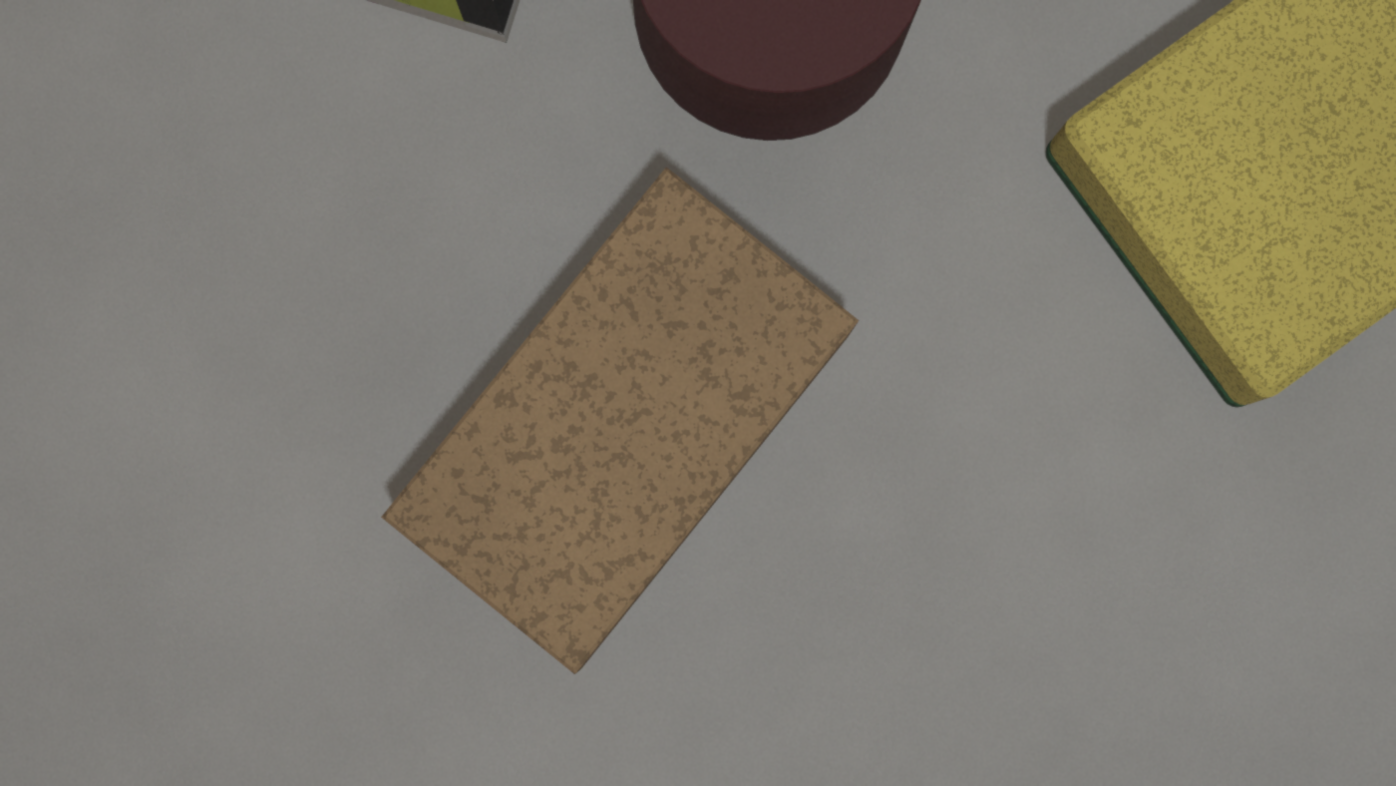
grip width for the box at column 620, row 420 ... 5.1 centimeters
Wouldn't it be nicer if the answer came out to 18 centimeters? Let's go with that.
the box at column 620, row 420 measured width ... 5.1 centimeters
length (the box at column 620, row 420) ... 9.3 centimeters
